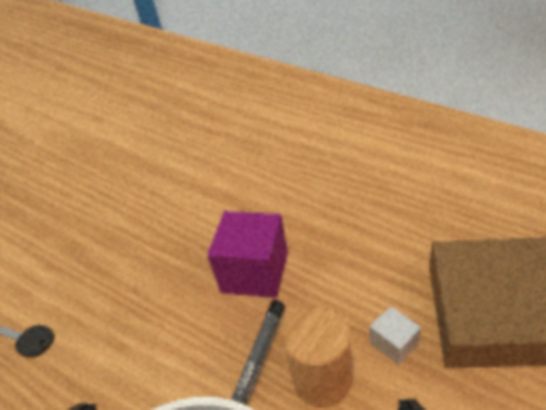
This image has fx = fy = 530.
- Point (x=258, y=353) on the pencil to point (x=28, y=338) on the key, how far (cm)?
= 16.2
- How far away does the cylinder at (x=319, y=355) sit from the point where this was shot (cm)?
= 27
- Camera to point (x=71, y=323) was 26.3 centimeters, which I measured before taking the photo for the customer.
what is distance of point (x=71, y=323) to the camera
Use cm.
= 26.3
